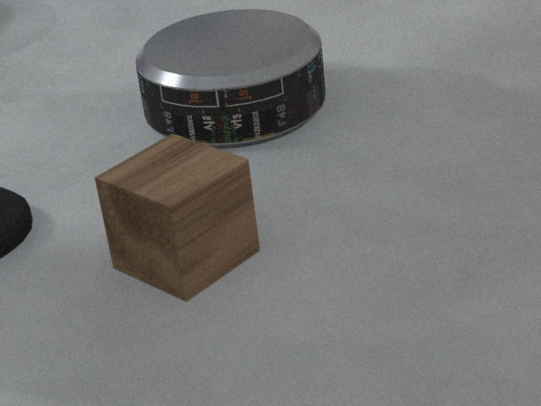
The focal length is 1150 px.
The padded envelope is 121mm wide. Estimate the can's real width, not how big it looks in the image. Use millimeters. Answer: 83mm
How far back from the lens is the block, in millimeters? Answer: 395mm
